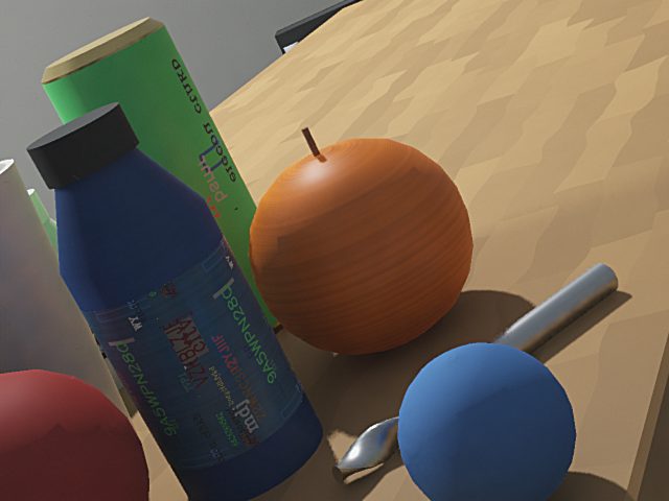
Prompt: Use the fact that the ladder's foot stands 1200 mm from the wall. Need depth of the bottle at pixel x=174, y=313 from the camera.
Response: around 328 mm

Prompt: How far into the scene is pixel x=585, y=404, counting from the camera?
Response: around 311 mm

